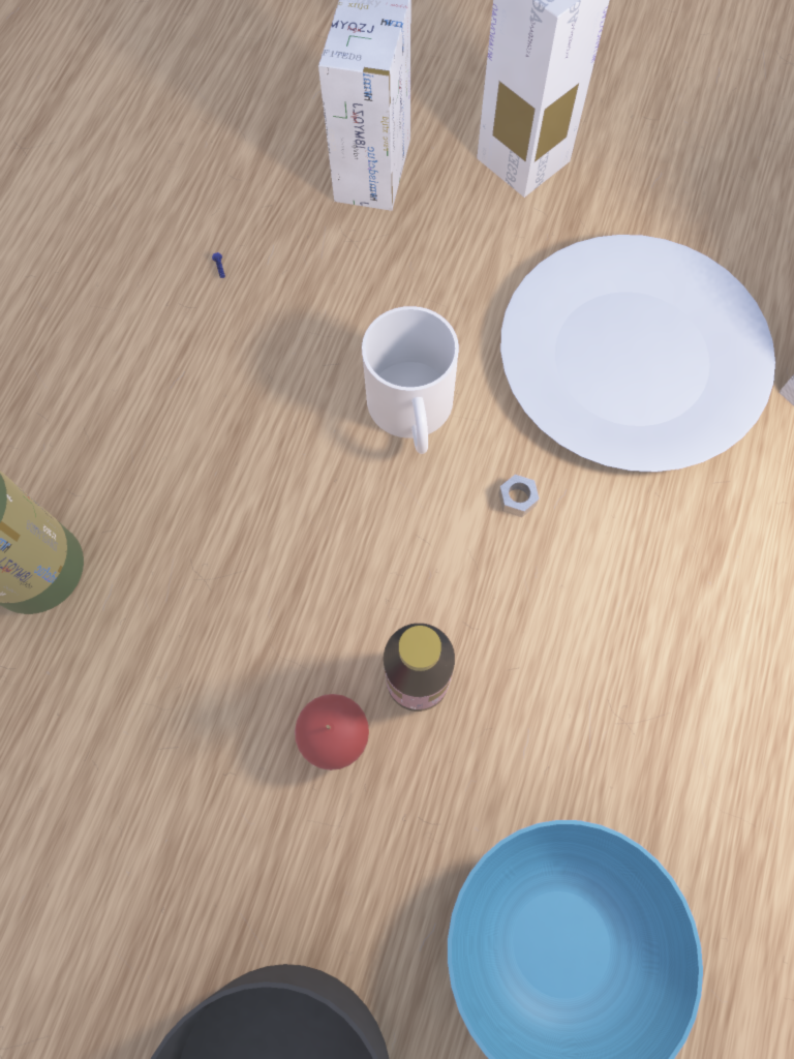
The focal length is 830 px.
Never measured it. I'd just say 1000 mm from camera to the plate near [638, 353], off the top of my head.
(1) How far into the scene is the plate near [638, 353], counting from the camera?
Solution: 822 mm
